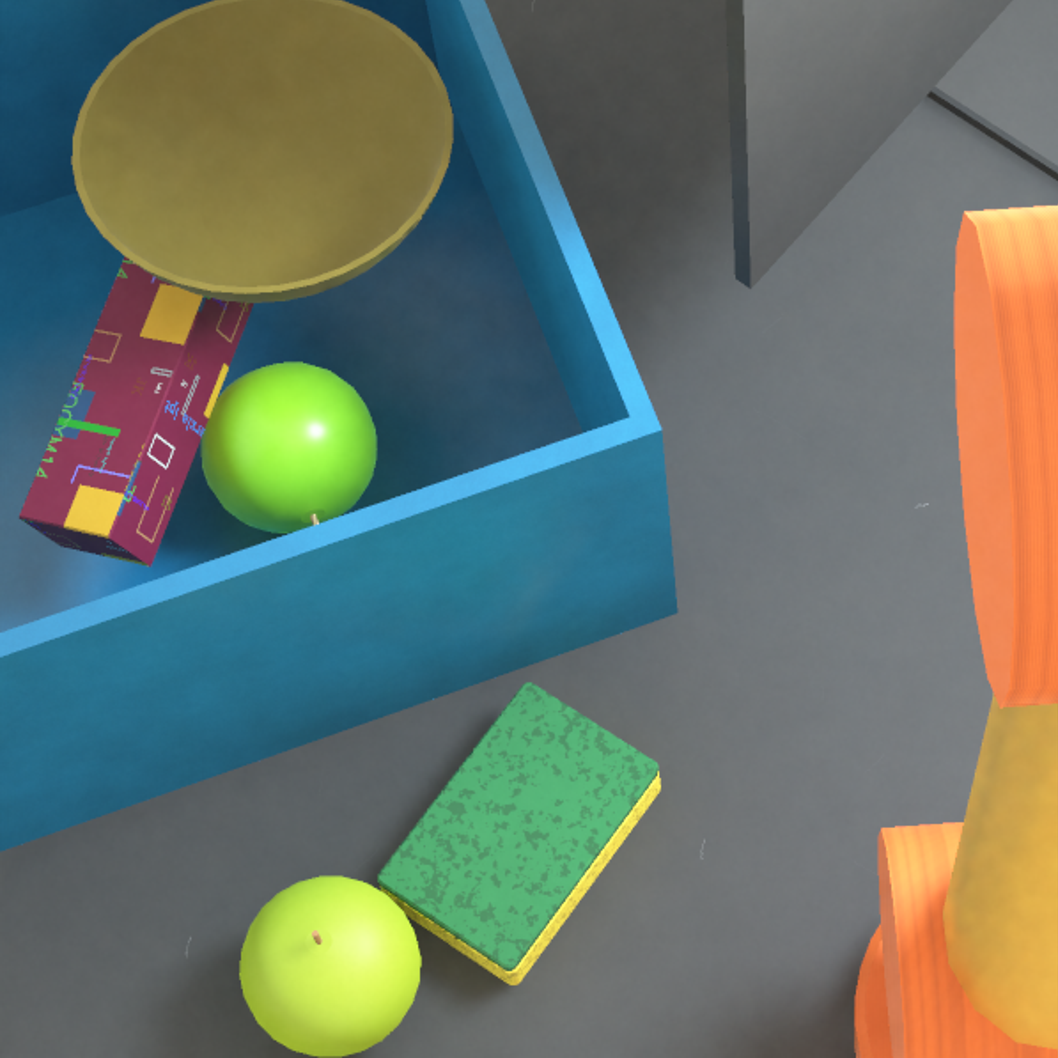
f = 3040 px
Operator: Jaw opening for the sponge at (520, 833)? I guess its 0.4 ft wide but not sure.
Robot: 0.2 ft, roughly.
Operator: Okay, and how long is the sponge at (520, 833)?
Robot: I'd put the sponge at (520, 833) at 0.3 ft.
